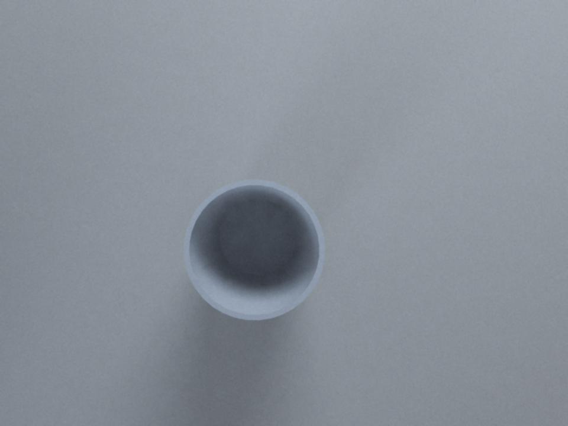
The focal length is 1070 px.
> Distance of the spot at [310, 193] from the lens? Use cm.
64.9
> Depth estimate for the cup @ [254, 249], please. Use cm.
64.7
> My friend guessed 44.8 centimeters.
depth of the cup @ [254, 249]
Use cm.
64.7
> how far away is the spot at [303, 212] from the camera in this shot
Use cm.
57.6
